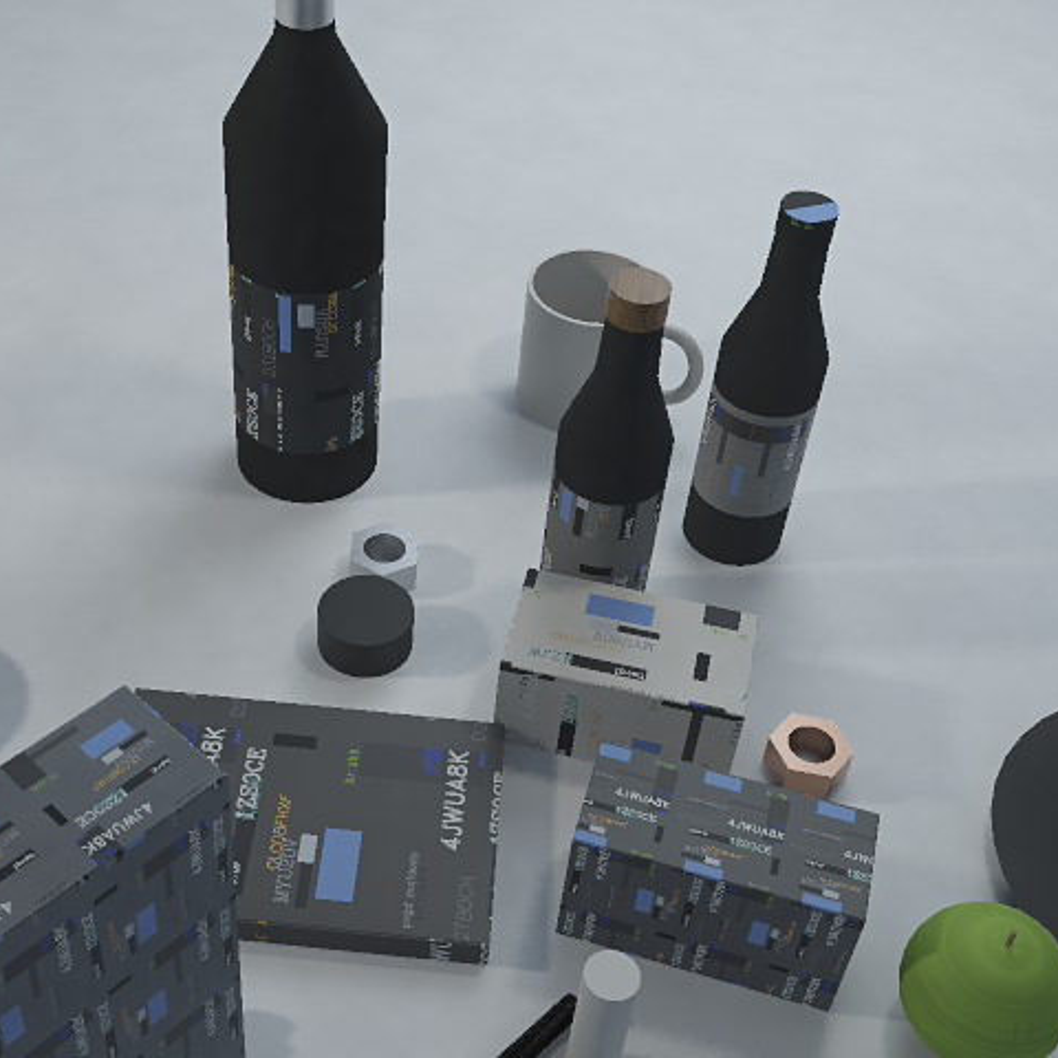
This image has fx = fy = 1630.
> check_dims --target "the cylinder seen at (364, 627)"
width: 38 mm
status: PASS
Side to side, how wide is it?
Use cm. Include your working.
Physical span ≈ 3.8 cm (given)
There's nothing to calculate: the width is 3.8 cm.
